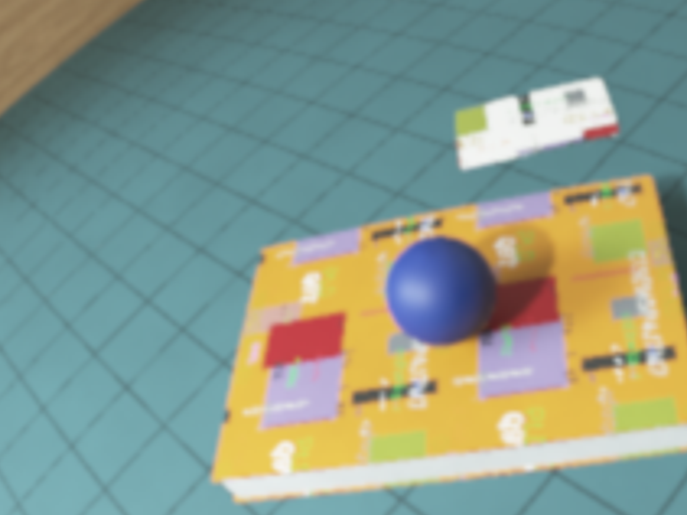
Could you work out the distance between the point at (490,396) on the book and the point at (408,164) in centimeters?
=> 18.1 cm.
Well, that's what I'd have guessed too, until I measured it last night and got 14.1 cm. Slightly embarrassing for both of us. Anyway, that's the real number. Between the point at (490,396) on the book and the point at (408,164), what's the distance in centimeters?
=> 14.1 cm.
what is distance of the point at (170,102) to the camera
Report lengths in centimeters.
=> 47 cm.
